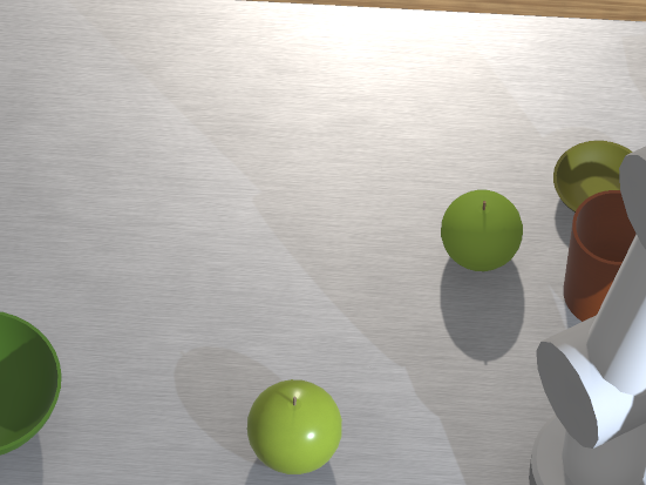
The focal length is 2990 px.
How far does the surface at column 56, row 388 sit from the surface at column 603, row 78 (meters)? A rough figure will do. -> 0.6 meters
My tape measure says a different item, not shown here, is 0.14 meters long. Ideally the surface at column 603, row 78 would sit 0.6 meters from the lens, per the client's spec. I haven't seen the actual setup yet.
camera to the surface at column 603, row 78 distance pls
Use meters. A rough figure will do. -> 2.7 meters
